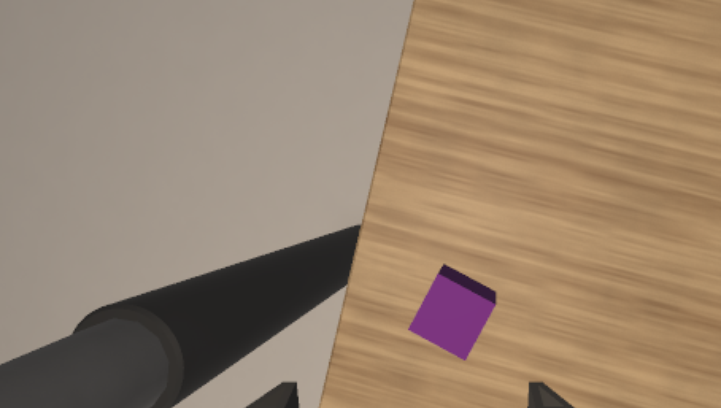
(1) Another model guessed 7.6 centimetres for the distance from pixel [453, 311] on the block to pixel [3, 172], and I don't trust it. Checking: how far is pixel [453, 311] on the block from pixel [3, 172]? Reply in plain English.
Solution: About 126 centimetres.
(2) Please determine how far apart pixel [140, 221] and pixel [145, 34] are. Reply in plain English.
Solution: Roughly 38 centimetres in a straight line.
